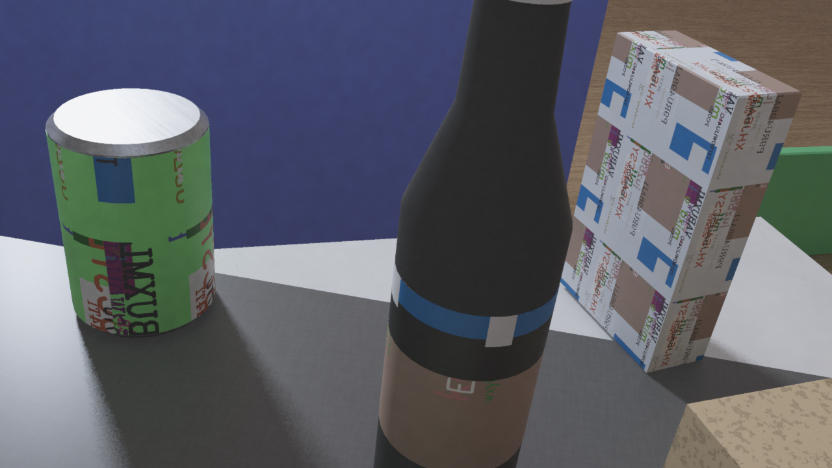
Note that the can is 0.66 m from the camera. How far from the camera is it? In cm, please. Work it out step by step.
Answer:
Distance = 66.0 cm (your figure)
Answer: 66.0 cm
